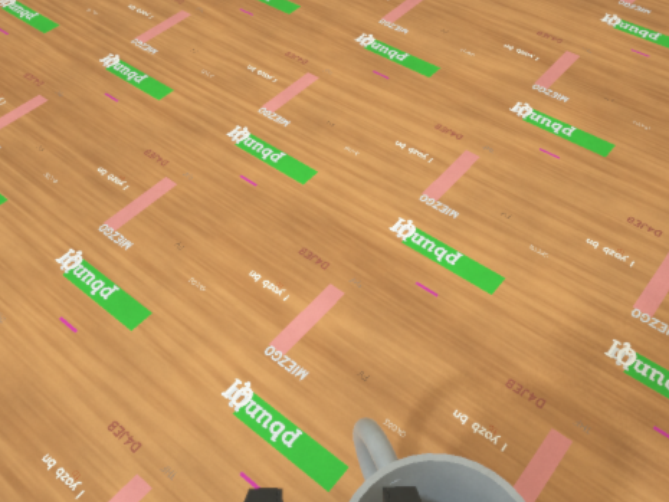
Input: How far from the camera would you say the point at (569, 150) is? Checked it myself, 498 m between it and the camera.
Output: 498 m can't be right. It looks like about 498 millimetres.
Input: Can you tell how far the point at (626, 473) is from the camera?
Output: Approximately 338 millimetres.
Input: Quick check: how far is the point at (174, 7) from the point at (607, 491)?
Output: Approximately 567 millimetres.
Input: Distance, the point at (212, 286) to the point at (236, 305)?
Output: Approximately 24 millimetres.
